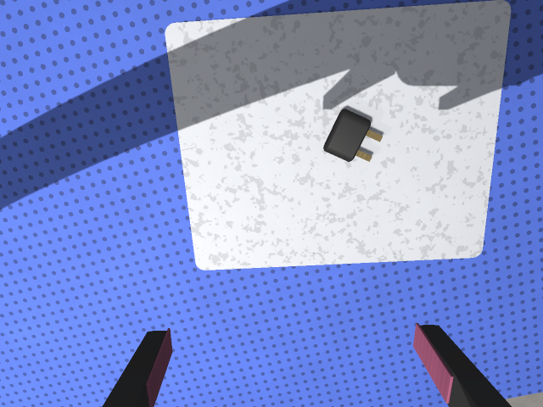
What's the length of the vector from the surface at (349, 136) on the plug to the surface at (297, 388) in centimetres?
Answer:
Roughly 32.9 cm
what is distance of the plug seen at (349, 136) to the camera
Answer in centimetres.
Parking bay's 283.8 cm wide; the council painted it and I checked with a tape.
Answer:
Roughly 35.8 cm
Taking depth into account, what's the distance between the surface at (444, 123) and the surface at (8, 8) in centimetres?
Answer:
Roughly 43.7 cm
